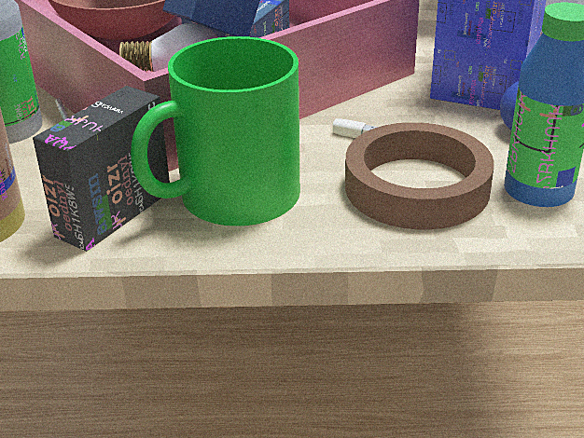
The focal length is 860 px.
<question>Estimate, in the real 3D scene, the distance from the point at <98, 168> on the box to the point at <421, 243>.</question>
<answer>approximately 206 mm</answer>
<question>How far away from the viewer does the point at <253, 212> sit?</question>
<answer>approximately 562 mm</answer>
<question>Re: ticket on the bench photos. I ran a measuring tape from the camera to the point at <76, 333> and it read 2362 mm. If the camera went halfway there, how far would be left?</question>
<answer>1181 mm</answer>
